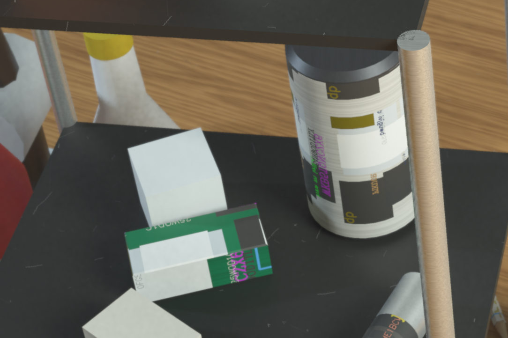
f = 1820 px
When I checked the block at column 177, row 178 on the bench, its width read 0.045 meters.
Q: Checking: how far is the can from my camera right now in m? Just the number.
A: 0.924
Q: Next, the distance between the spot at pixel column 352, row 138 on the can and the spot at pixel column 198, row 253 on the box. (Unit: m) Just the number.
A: 0.103
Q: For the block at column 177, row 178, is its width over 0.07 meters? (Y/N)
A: N
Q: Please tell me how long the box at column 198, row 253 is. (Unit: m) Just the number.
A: 0.072
